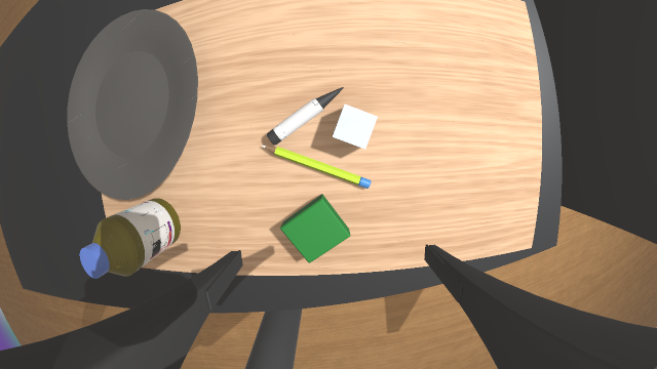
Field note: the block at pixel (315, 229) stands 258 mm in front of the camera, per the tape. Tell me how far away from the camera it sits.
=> 258 mm
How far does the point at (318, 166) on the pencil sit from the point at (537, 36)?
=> 340 mm
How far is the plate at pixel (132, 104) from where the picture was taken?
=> 254 mm
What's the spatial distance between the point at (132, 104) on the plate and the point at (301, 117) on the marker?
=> 215 mm
